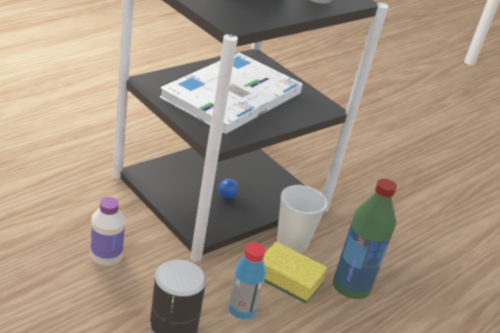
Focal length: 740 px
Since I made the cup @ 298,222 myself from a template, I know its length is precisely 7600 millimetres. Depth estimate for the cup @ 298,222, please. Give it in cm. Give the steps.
7600 millimetres can't be right, so I'll go by the picture.
Physical size ≈ 10.9 cm
Edges: (283, 244), (309, 187)
Size in pixels = √((309 - 283)² + (244 - 187)²) = 63 px
Distance from the camera = focal length × physical size / size in pixels = 740 × 10.9 / 63 = 128.0 cm
